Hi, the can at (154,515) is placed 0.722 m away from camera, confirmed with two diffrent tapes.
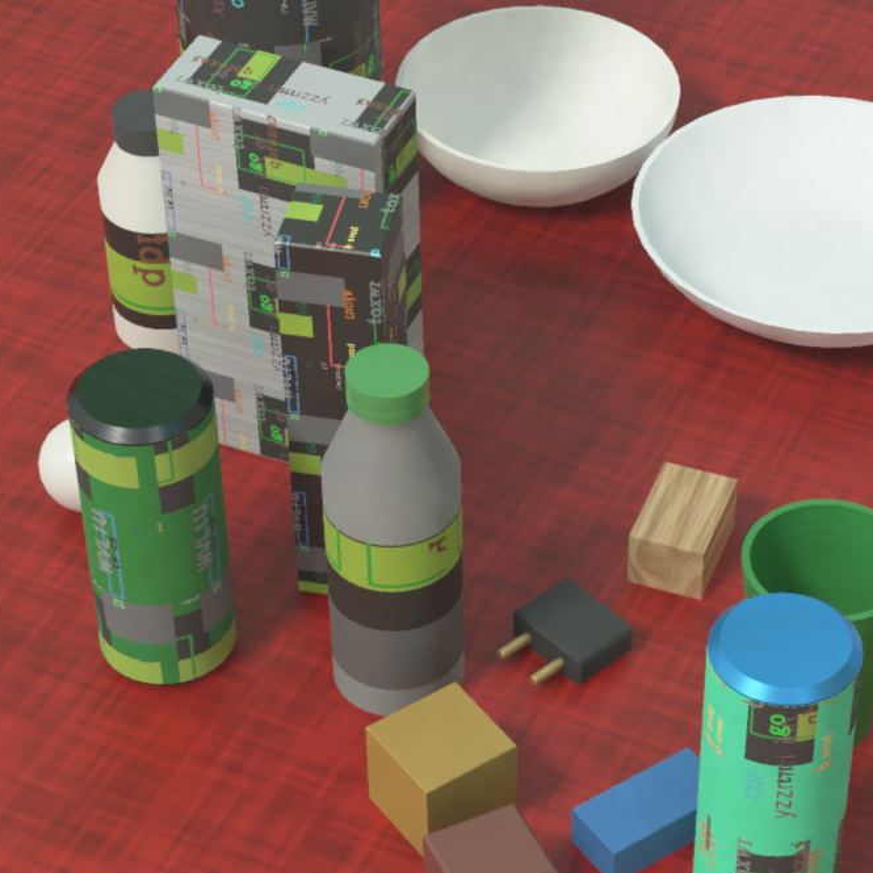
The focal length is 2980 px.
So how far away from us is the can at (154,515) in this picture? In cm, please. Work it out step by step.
Distance ≈ 72.2 cm (given)
There's nothing to calculate: the depth is 72.2 cm.
